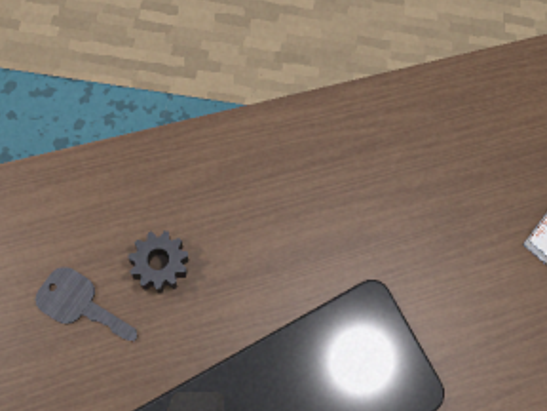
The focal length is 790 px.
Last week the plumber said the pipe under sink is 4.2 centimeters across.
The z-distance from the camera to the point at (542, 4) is 148 centimeters.
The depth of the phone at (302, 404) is 41.5 centimeters.
